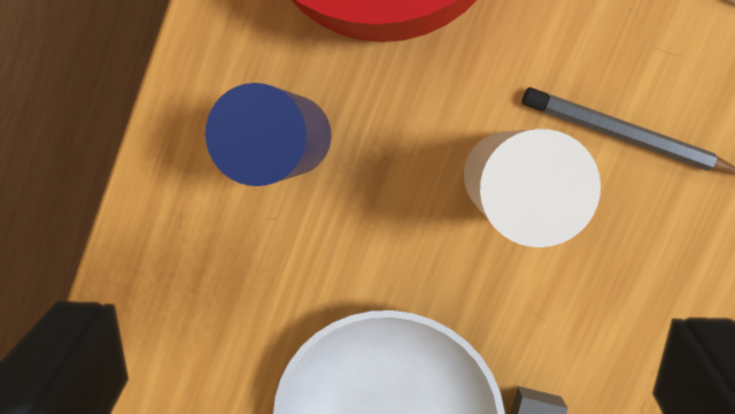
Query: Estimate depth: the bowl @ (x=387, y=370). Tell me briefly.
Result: 12 inches or so.
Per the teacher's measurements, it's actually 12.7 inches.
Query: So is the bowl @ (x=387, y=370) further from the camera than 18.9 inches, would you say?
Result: No.
